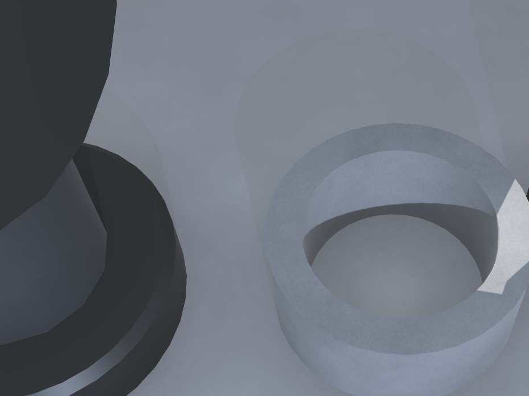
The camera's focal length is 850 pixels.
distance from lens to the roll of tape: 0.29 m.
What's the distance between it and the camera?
0.29 m
